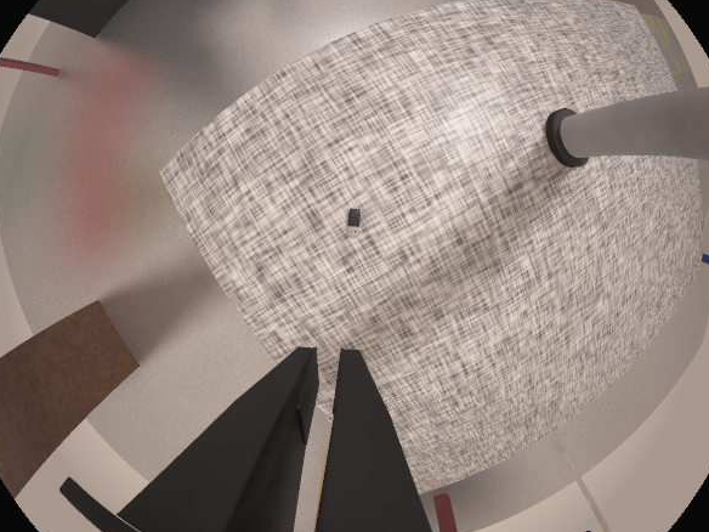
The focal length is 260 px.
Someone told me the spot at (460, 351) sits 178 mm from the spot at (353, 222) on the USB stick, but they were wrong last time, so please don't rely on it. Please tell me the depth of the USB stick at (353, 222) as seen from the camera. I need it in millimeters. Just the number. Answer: 298
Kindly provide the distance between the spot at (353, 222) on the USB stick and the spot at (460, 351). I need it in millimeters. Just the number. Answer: 248
